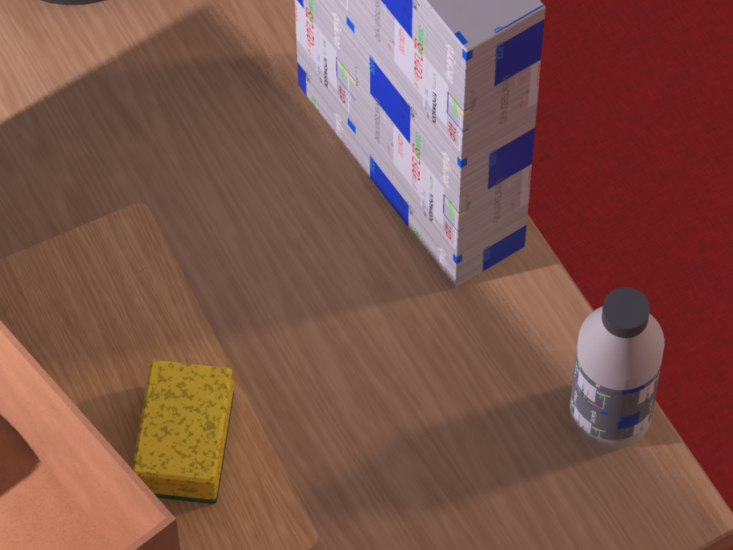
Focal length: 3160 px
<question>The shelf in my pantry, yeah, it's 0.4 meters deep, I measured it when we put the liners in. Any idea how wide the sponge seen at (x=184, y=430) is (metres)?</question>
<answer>0.06 meters or so.</answer>
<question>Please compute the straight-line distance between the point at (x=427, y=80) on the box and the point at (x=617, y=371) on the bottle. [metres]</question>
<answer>It comes to 0.22 meters.</answer>
